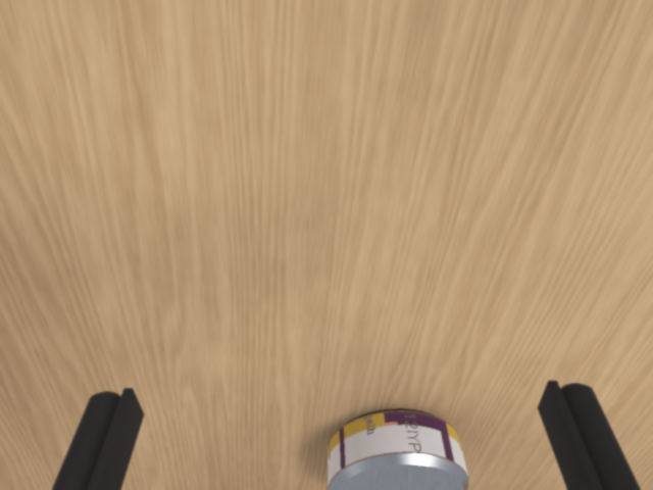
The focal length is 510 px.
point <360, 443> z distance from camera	29.4 centimeters
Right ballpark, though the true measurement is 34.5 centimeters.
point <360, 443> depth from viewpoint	34.5 centimeters
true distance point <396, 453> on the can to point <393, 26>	25.8 centimeters
